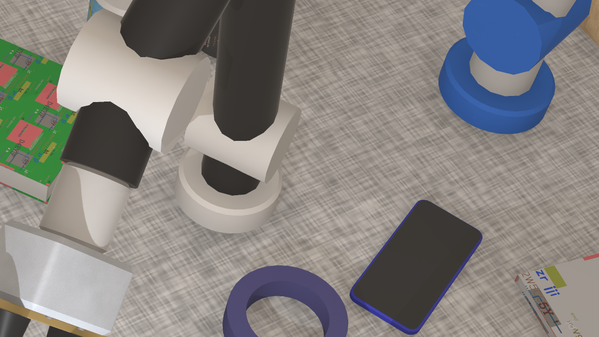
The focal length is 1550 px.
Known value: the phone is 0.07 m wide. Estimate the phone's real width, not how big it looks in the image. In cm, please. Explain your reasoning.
True span = 7.0 cm (as stated)
No estimate is needed, so the answer is 7.0 cm.
